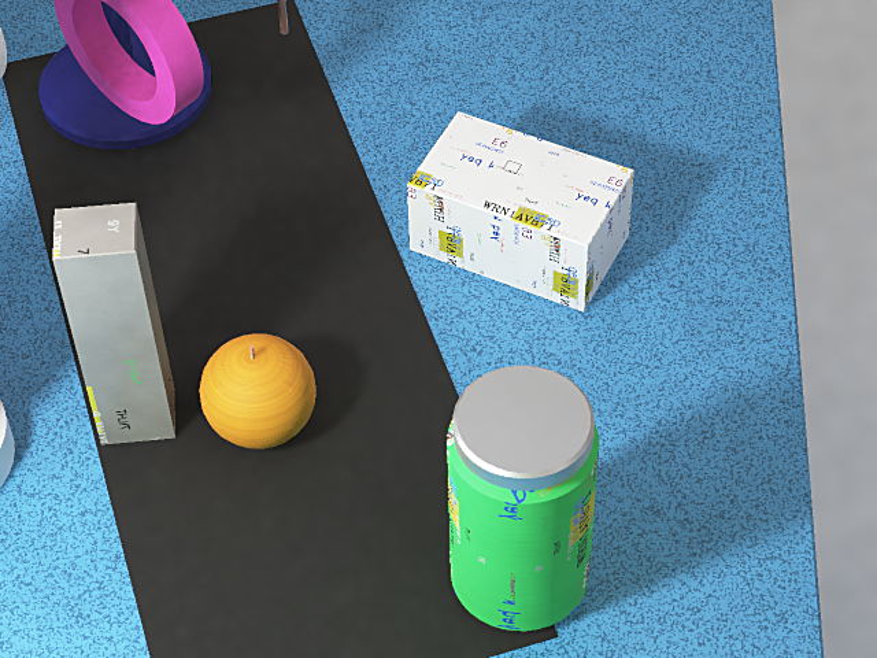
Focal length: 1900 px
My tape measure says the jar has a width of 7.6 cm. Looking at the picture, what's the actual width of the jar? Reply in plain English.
The answer is 7.6 cm.
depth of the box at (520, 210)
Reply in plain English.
The depth is 118.6 cm.
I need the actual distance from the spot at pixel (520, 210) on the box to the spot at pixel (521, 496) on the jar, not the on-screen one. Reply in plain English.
It comes to 27.4 cm.
